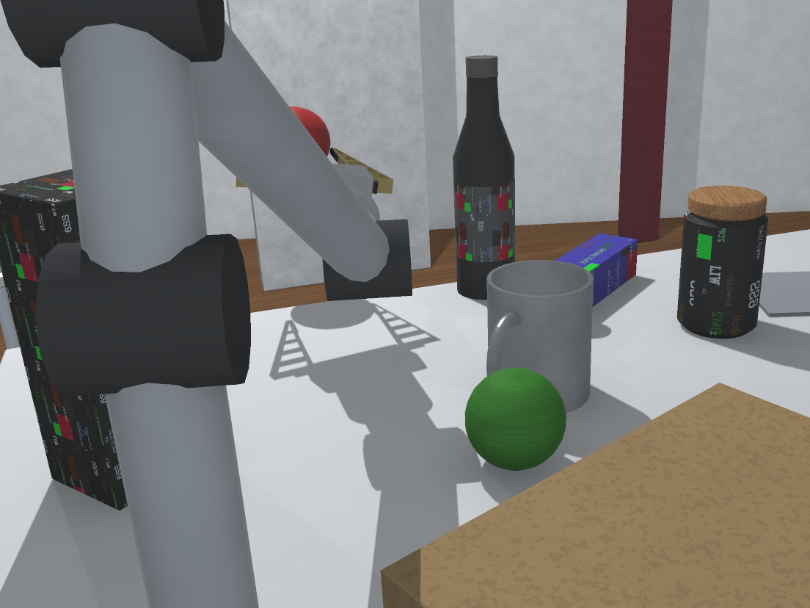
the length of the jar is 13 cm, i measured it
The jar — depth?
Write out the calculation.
True span = 13.0 cm, as given
Edge pixels: (715, 338), (729, 186)
Apparent span = √((729 − 715)² + (338 − 186)²) = 153 px
Focal length ≈ 850 px
Depth = focal length × true span ÷ apparent span = 850 × 13.0 ÷ 153 = 72.2 cm
